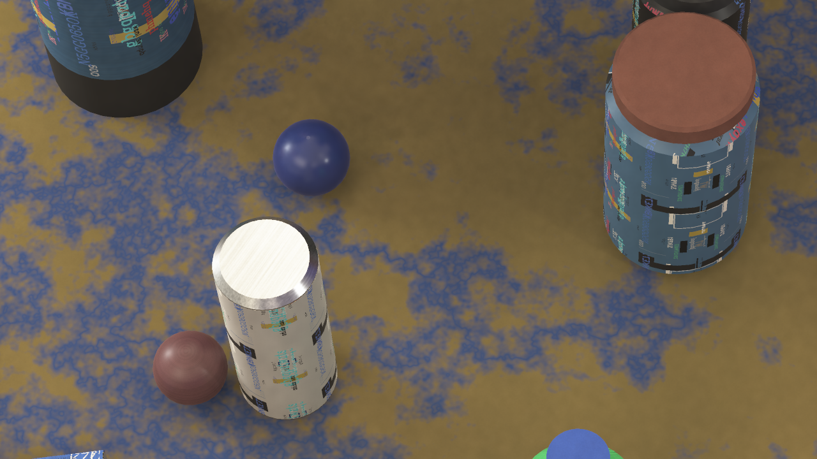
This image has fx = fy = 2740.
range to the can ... 136 centimeters
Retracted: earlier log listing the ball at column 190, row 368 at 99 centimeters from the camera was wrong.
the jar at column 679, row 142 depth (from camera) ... 137 centimeters
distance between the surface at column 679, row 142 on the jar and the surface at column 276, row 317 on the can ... 22 centimeters
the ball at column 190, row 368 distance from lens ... 144 centimeters
